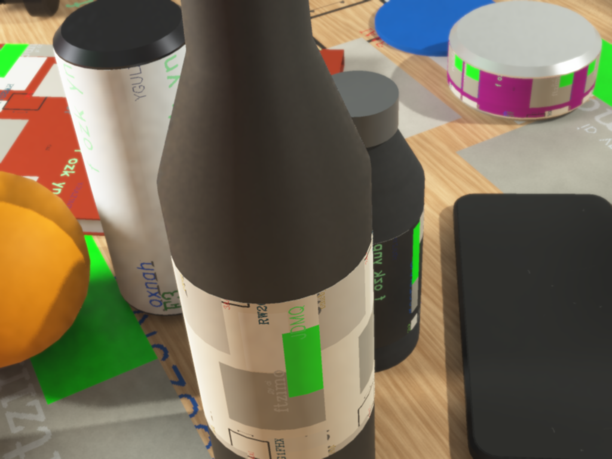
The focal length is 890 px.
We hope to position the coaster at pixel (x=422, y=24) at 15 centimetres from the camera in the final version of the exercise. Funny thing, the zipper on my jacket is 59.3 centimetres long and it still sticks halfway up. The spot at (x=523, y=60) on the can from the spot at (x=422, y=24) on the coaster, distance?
about 11.8 centimetres
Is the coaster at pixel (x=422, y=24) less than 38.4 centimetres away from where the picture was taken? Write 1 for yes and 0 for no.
0
